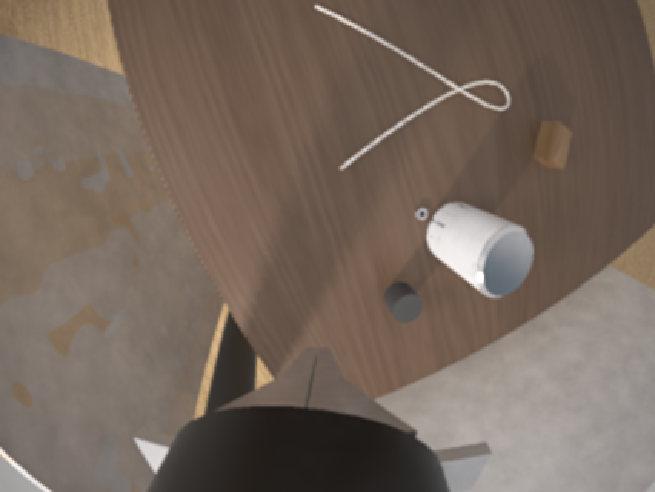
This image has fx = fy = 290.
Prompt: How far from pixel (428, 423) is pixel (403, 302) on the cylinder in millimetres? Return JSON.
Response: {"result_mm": 438}

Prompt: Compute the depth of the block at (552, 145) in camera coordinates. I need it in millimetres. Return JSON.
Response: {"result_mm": 289}

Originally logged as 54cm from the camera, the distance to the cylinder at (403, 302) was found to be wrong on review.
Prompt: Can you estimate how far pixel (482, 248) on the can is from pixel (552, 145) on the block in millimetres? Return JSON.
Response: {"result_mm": 213}

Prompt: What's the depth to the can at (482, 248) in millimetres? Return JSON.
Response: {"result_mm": 234}

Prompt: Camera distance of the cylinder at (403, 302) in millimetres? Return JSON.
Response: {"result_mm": 323}

